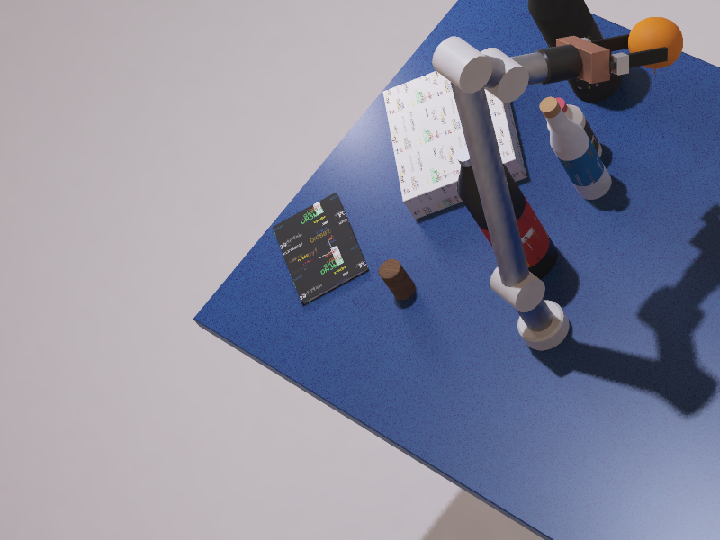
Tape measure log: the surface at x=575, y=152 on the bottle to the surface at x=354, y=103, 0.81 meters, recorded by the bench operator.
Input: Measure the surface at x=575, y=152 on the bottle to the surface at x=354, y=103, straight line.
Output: 0.81 meters.
